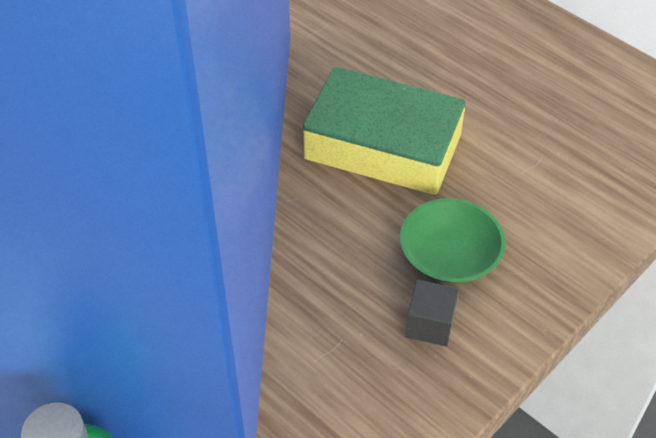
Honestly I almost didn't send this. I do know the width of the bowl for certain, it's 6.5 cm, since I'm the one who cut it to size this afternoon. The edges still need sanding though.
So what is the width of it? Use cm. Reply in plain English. The answer is 6.5 cm.
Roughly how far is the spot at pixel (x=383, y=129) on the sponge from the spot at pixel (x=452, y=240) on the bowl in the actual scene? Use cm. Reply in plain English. I get 8.7 cm.
